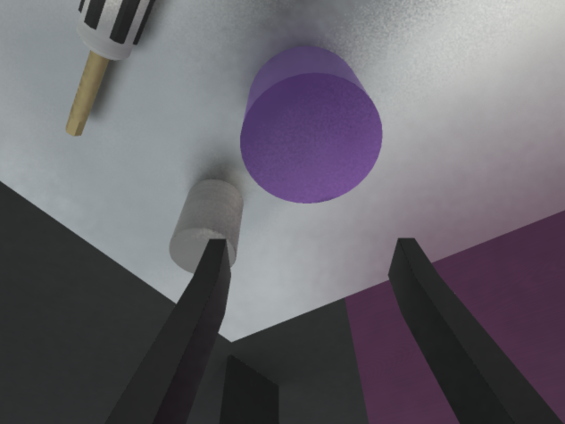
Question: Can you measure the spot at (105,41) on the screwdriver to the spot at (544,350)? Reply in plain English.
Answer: Estimated: 60.9cm.

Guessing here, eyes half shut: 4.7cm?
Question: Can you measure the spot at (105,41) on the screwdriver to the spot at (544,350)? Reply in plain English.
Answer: My estimate is 60.9cm.

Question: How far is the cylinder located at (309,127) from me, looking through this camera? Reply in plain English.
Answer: Around 13.1cm.

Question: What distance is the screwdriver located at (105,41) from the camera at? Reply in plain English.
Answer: Depth: 13.2cm.

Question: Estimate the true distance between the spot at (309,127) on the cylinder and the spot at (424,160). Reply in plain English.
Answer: It comes to 9.4cm.

